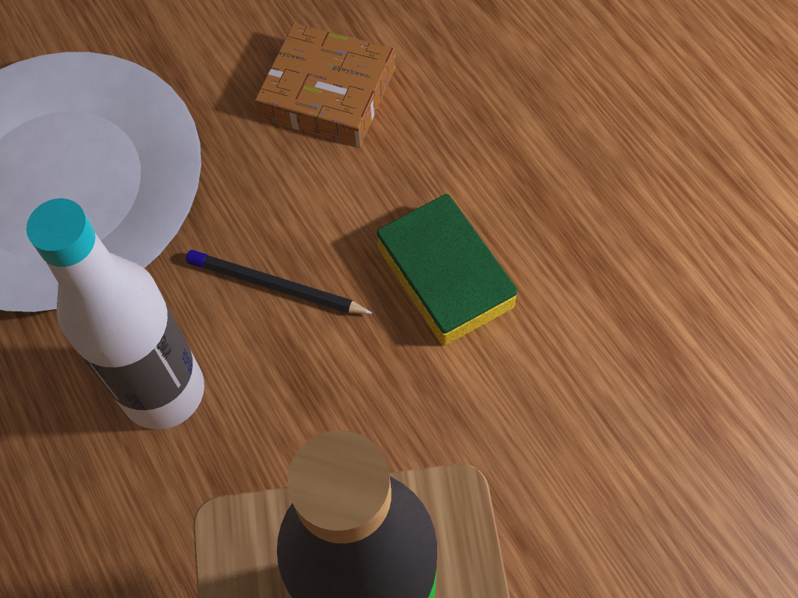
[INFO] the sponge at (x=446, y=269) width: 0.063 metres
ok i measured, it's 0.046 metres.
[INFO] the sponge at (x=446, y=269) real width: 0.046 metres
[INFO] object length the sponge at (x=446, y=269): 0.069 metres
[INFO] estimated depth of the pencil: 0.533 metres
